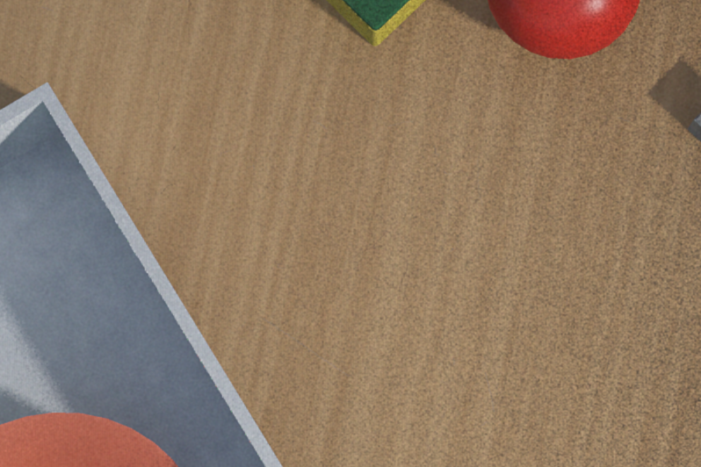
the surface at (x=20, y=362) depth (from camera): 1.166 metres
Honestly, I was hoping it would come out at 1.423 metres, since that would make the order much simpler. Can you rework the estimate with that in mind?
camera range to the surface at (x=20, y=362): 1.166 metres
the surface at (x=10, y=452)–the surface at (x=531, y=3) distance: 0.336 metres
